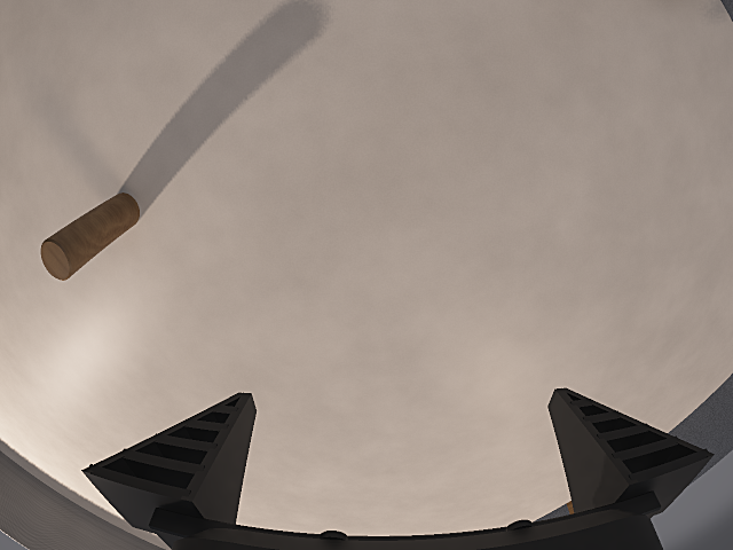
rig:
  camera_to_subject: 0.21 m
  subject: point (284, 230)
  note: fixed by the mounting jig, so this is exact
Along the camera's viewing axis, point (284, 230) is 0.21 m out.
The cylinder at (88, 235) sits 0.154 m from the camera.
